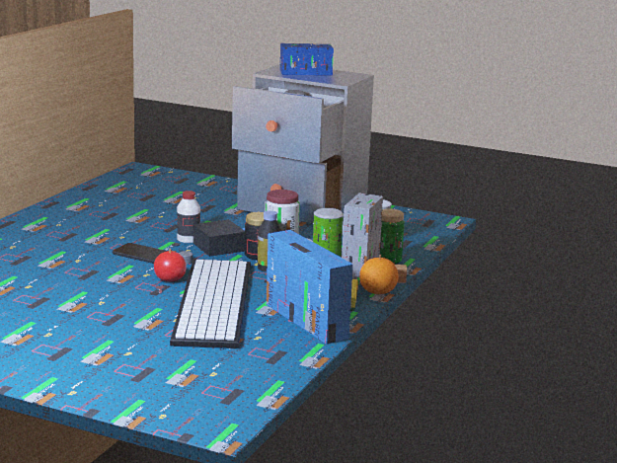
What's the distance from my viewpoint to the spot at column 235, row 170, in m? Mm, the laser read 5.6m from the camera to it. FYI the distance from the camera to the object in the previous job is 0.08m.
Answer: 5.6m.
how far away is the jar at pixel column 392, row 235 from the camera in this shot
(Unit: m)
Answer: 2.29m.
